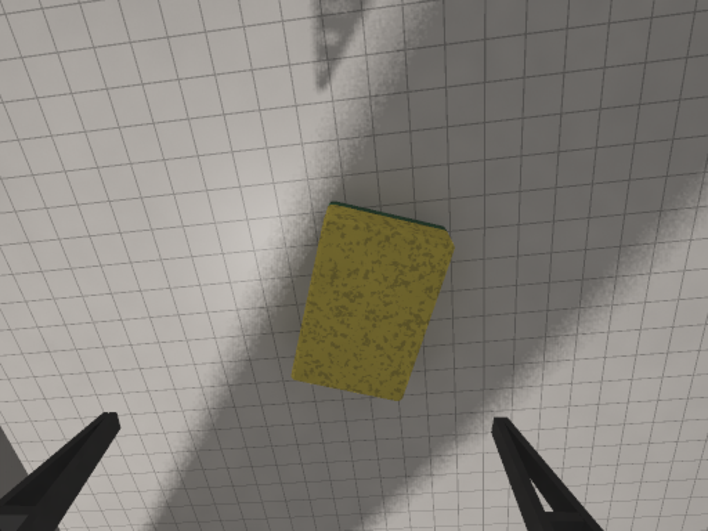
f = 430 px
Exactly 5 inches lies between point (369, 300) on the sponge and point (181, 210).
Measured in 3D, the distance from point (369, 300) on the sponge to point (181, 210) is 5 inches.
